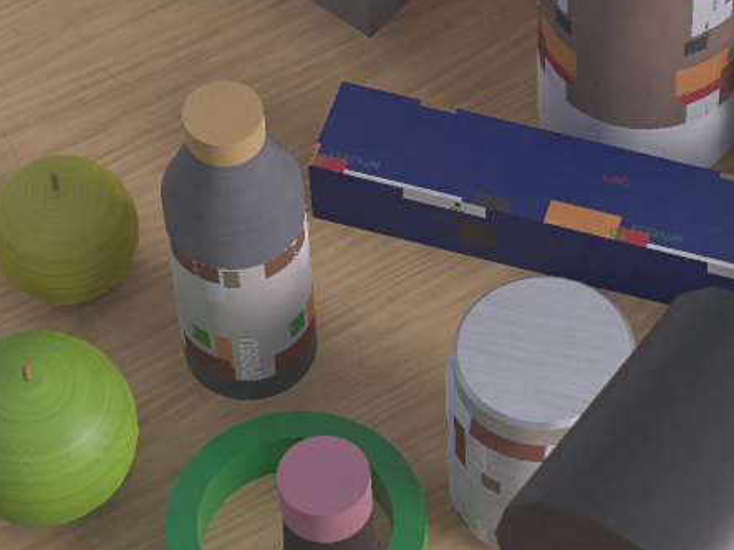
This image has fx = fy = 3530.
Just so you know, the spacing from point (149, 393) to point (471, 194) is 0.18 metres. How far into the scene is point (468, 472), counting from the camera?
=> 1.58 metres.
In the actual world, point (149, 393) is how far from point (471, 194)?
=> 0.18 metres.
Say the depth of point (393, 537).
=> 1.6 metres.
